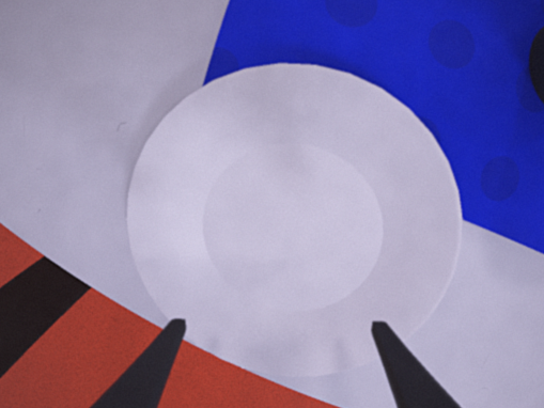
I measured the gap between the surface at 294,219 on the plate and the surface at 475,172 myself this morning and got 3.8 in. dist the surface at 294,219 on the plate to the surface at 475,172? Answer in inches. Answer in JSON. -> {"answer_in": 3.8}
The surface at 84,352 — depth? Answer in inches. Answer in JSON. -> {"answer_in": 43.4}
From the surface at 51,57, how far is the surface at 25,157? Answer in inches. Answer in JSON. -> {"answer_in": 2.7}
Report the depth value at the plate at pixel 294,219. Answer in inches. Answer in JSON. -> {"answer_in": 6.9}
